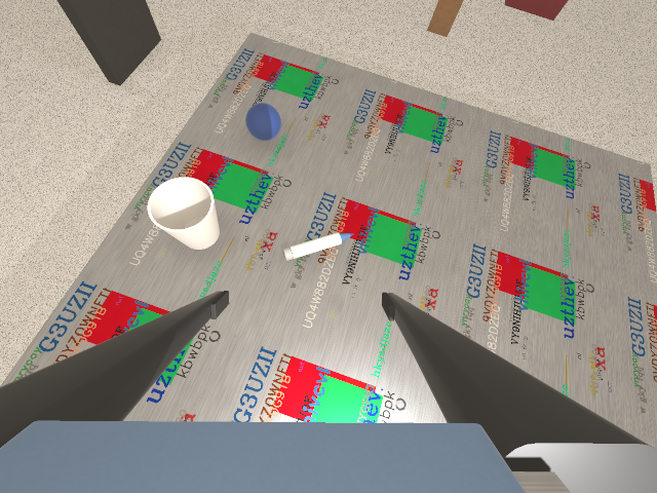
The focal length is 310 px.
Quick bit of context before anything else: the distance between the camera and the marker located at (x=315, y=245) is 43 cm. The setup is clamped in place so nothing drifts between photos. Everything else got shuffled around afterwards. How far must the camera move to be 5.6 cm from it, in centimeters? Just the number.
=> 37.4
